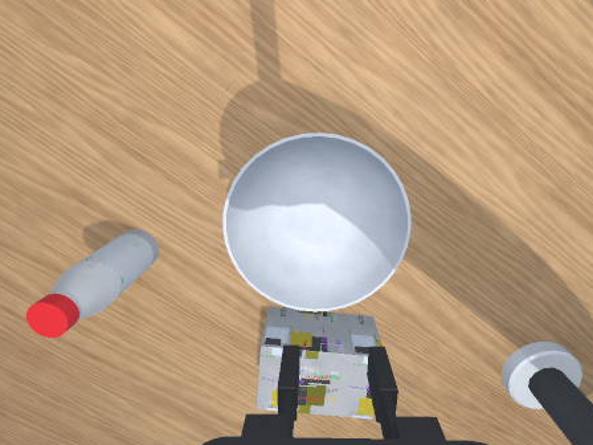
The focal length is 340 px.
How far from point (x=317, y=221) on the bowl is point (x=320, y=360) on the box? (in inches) around 5.6 inches
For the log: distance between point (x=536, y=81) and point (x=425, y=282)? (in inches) around 9.2 inches
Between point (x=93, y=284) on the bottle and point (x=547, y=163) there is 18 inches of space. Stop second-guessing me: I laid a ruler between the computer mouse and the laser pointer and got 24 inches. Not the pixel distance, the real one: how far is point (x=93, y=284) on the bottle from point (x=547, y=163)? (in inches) 18 inches
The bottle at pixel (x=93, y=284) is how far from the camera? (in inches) around 11.6 inches
